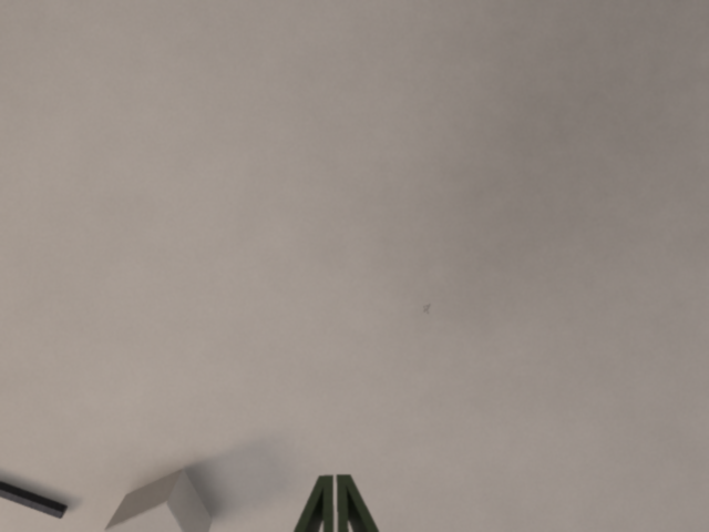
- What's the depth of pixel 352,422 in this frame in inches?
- roughly 9.6in
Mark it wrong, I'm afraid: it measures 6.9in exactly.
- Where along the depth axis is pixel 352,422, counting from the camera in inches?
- 6.9in
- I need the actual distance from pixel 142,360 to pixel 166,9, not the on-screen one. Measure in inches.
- roughly 3.6in
